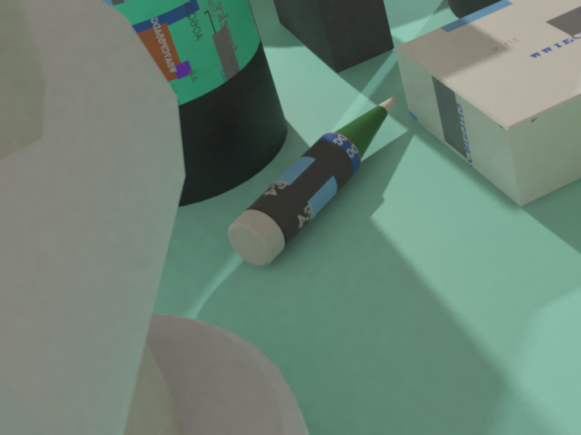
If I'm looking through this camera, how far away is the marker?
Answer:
I'd estimate 341 mm.
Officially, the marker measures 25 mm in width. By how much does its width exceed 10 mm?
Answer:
That comes to 15 mm.
